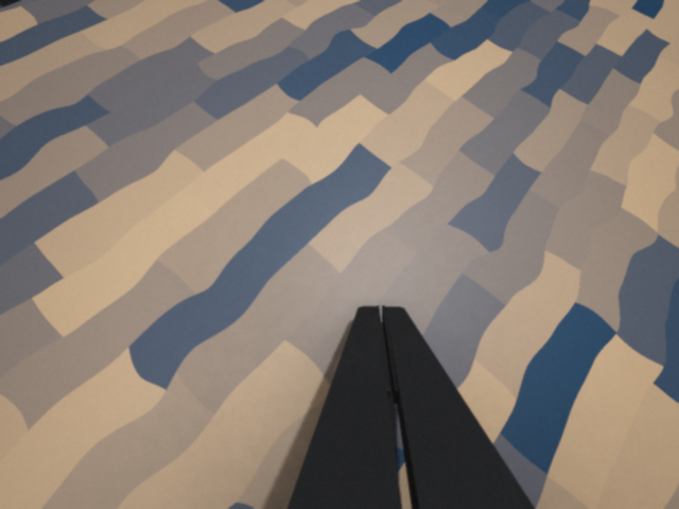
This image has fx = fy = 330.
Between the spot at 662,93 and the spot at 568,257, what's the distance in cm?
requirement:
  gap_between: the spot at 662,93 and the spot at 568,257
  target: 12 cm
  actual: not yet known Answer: I get 15 cm.
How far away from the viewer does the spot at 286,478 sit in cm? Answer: 10 cm from the camera.
